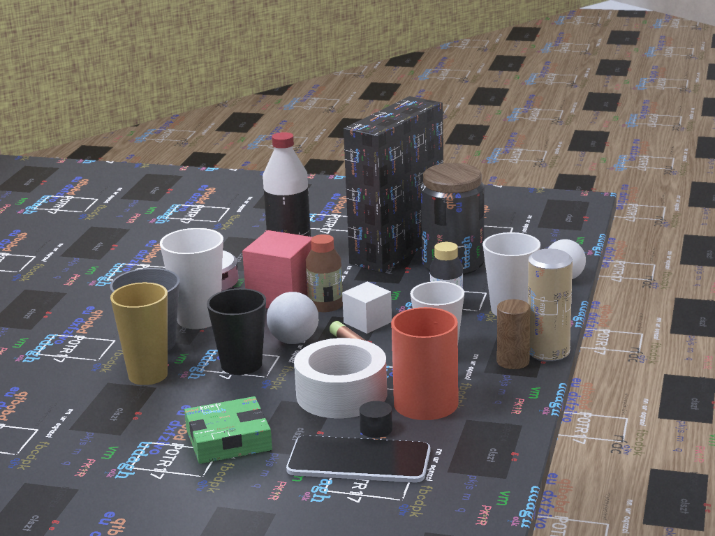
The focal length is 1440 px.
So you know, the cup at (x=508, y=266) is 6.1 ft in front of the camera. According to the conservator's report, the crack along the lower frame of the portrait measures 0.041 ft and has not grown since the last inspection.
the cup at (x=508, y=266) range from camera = 6.1 ft
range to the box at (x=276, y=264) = 6.3 ft
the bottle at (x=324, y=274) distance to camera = 6.3 ft
